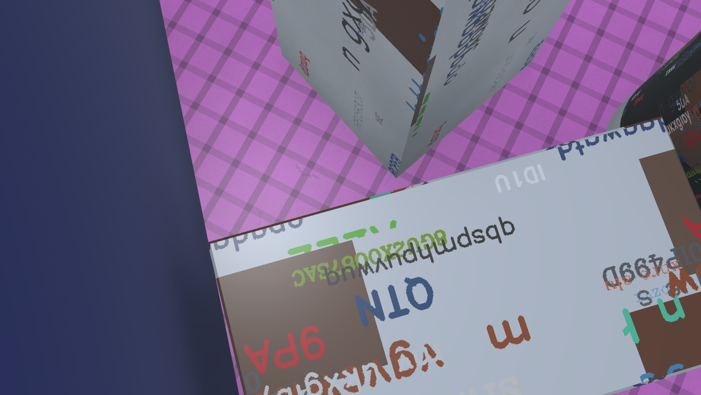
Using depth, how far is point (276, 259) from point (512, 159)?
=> Looks like 7 centimetres.
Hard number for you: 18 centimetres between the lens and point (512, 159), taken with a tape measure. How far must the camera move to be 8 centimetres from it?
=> Going by the figure you gave, it's 10 centimetres.
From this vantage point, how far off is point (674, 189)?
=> 17.8 centimetres.
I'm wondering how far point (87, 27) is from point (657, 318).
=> Straight line: 15.4 centimetres.
